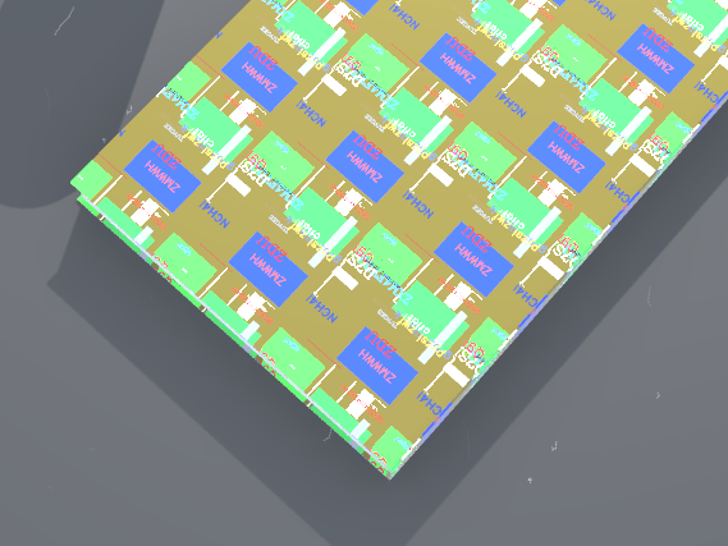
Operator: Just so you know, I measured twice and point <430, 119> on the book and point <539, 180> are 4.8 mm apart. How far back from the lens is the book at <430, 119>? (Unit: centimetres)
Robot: around 68.9 cm
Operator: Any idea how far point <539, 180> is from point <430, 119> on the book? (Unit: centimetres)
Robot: That 4.8 mm doesn't fit this picture. I'd estimate 4.8 cm.
